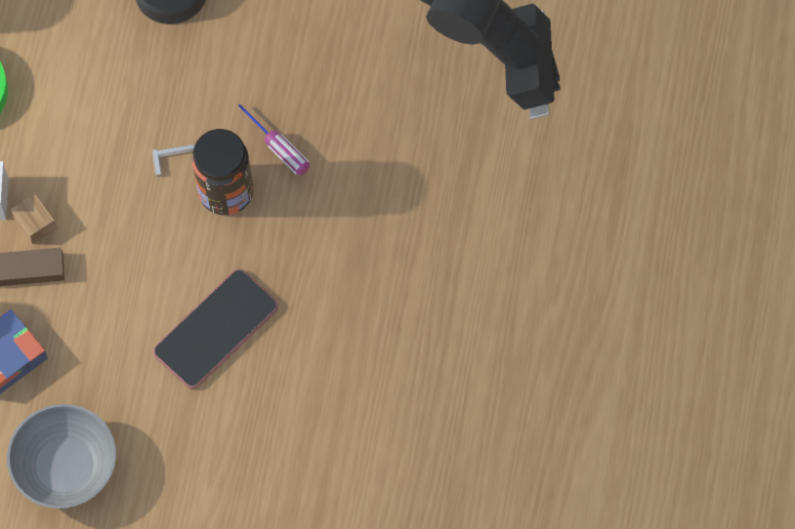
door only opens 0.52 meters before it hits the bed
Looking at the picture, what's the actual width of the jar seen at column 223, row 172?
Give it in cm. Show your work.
Depth ≈ 399.4 cm
Opposite edges: (195, 176), (250, 167)
Span in the image = √((250 − 195)² + (176 − 167)²) = 56 px
Focal length ≈ 3550 px
Real span = depth × span in the image / focal length = 399.4 × 56 / 3550 = 6.3 cm
